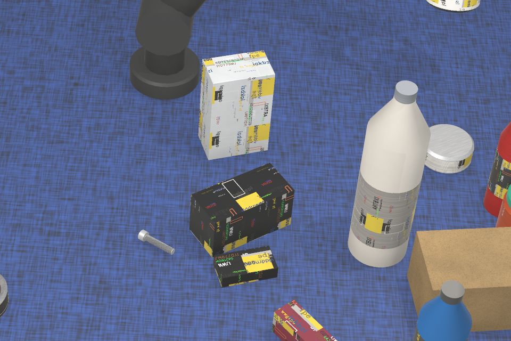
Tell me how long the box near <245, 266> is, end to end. 0.09m.
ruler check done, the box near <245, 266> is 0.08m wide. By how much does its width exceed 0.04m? 0.04m.
